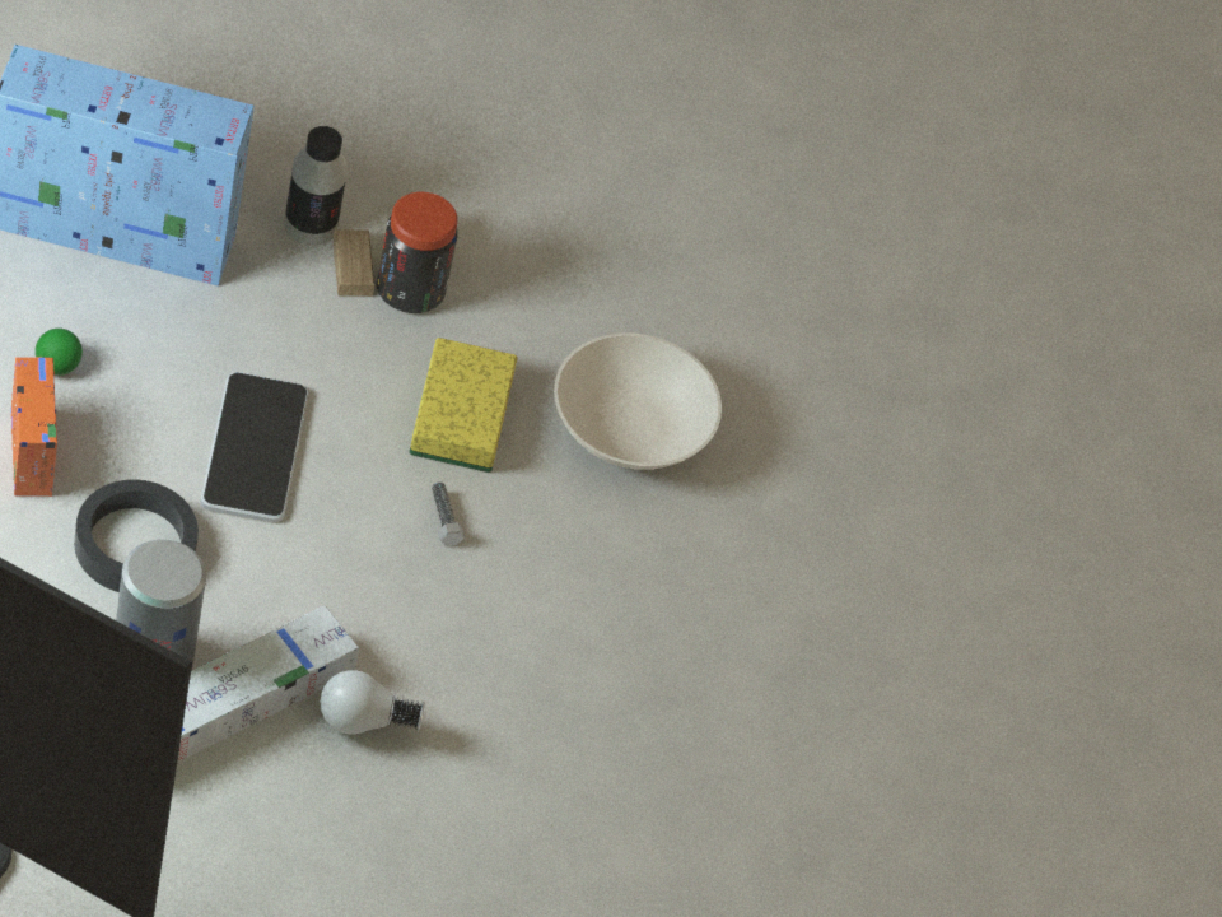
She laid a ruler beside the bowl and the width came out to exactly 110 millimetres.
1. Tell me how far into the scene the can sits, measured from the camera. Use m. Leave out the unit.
2.68
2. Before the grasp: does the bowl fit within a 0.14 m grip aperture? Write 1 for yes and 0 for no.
1
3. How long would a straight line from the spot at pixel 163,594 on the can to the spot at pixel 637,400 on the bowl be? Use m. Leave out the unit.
0.42
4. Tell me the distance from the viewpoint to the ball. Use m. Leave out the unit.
2.87
